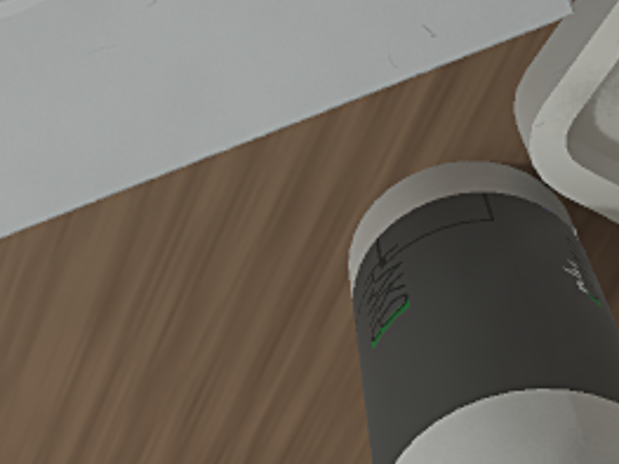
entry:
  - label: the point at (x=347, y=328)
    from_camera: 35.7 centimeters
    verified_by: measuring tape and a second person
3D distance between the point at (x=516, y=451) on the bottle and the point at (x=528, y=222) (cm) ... 8.3
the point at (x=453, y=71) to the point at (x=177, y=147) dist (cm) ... 7.4
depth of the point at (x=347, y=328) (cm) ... 35.7
